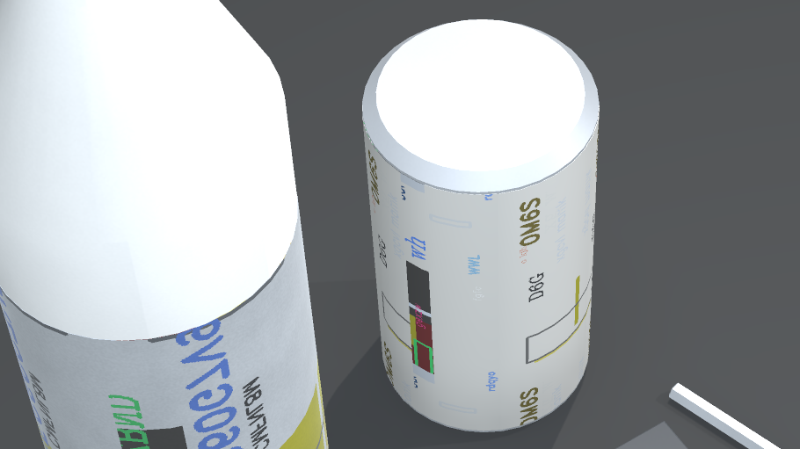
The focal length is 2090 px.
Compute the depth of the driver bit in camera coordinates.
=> 64.5 cm
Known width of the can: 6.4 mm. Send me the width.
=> About 6.4 cm, going by the photo. Is 6.4 mm a typo?
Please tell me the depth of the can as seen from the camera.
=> 57.1 cm
